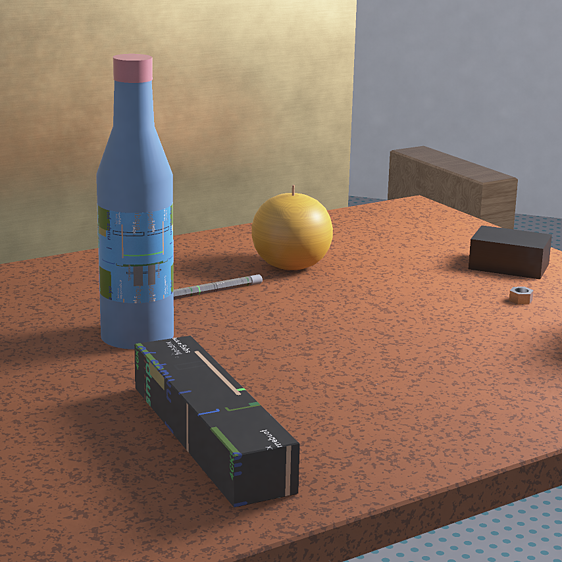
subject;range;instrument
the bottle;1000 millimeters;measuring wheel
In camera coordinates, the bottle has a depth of 1000 millimeters.
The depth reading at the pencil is 1167 millimeters.
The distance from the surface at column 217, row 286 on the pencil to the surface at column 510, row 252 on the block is 289 millimeters.
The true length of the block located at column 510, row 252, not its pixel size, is 77 millimeters.
